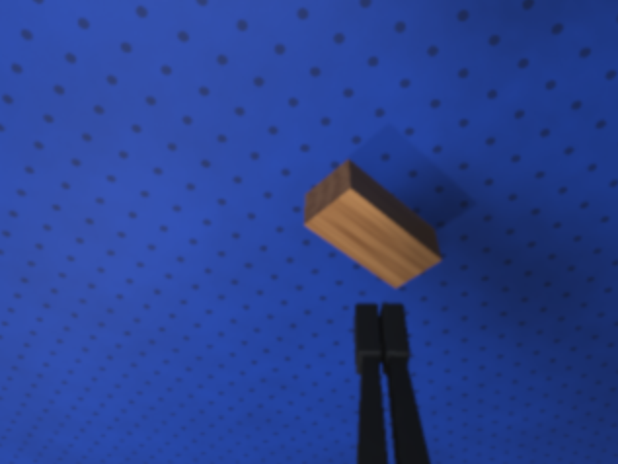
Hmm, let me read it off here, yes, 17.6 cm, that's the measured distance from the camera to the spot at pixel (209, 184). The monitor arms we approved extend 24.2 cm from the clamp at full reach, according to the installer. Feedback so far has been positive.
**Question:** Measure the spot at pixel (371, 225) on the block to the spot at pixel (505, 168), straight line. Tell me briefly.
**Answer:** I get 5.1 cm.

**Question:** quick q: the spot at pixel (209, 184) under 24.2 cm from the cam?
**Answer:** yes

